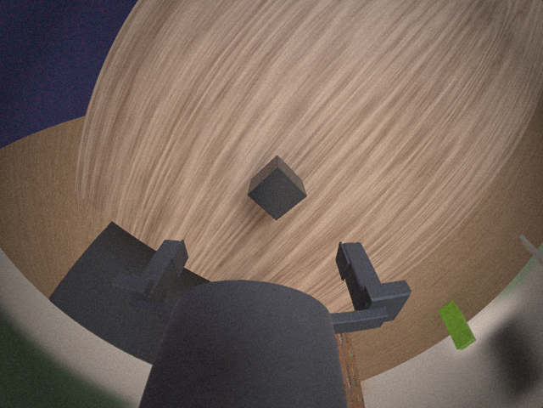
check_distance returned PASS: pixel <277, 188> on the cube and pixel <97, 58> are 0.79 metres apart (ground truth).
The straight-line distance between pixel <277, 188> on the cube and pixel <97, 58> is 0.79 metres.
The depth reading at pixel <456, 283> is 2.023 metres.
